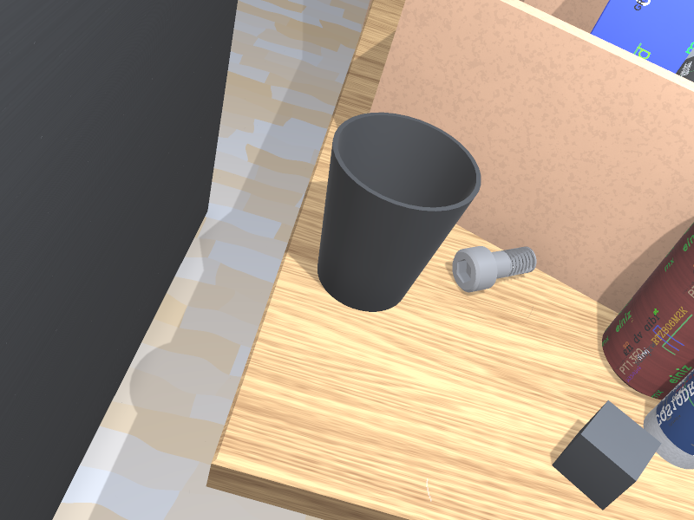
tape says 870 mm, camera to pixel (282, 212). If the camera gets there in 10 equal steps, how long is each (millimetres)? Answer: 87 mm
